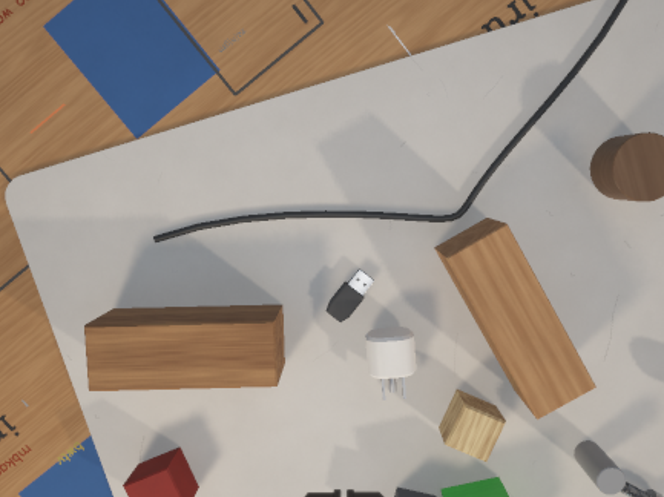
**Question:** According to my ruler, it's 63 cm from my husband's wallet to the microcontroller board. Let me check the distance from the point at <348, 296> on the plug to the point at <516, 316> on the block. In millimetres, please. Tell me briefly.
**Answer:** approx 102 millimetres

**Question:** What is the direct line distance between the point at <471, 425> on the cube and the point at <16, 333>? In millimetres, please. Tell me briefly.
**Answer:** Straight line: 295 millimetres.

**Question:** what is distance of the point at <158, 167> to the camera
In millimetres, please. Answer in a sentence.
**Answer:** The camera is 385 millimetres from the point at <158, 167>.

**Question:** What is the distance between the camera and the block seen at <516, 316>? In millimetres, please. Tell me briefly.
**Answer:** About 339 millimetres.

